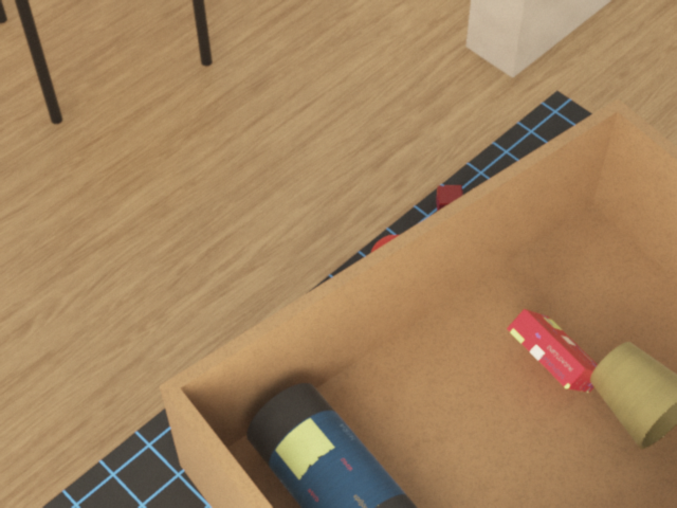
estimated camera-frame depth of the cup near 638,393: 1.2 m
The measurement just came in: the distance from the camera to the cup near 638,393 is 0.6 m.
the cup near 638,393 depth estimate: 0.6 m
